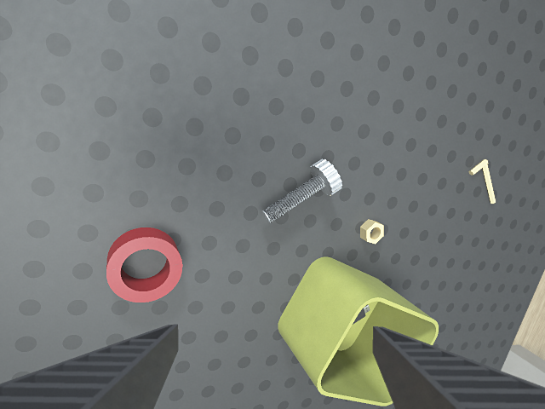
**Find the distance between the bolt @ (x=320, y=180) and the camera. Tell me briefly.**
Somewhere near 0.276 meters.

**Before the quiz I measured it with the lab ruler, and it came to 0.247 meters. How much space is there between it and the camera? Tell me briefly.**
0.247 meters, as you mentioned.

